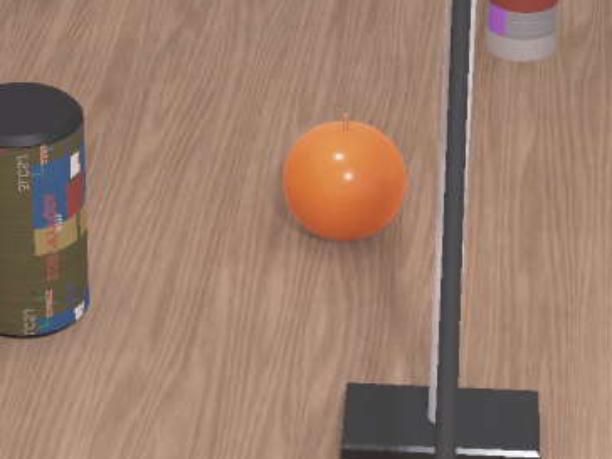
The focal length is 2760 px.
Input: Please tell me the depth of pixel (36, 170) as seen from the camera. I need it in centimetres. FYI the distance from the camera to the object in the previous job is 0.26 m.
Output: 140
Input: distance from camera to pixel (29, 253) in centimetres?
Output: 143
